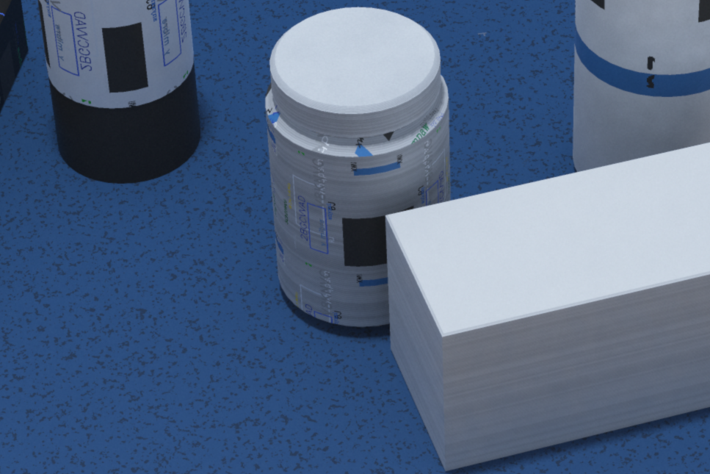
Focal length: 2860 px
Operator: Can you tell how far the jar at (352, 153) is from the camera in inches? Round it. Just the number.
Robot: 41
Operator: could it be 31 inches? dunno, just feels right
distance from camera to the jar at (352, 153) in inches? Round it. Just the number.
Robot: 41
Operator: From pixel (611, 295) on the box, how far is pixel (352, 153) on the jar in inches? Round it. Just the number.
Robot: 4
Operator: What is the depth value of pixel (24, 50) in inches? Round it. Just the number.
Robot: 49
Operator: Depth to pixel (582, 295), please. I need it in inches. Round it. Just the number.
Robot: 40
